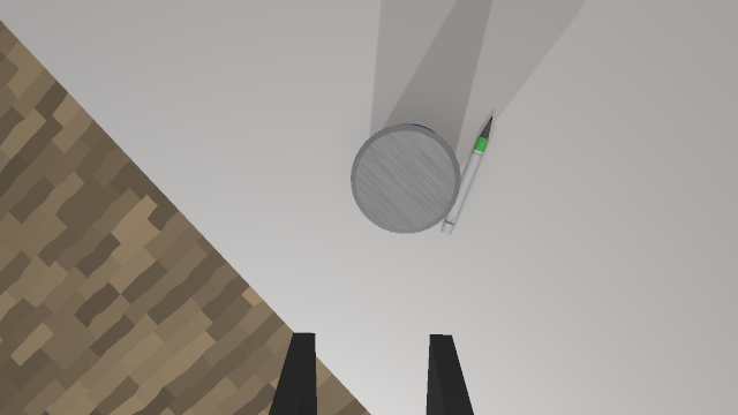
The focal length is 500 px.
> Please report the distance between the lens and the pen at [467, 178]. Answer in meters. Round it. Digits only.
0.43
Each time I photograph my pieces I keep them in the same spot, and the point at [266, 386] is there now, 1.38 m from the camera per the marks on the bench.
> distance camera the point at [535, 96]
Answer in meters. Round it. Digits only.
0.42
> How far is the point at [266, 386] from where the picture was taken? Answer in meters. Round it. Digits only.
1.38
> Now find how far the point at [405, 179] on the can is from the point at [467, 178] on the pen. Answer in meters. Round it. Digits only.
0.11
